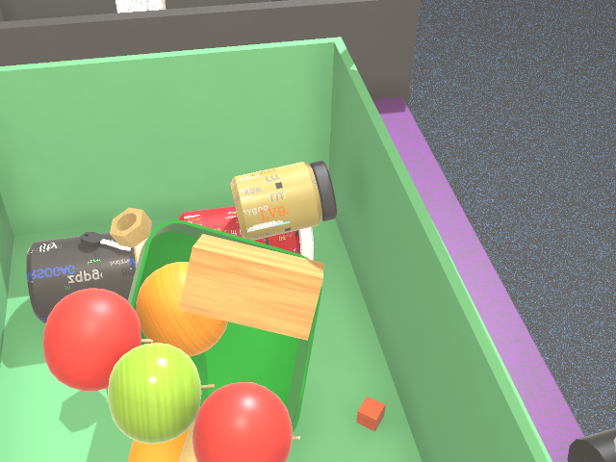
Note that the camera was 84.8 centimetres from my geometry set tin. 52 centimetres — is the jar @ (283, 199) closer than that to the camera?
No
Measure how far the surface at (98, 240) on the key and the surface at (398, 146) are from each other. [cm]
46 centimetres
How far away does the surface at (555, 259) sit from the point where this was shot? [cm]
184.8 centimetres
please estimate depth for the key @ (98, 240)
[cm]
77.8 centimetres
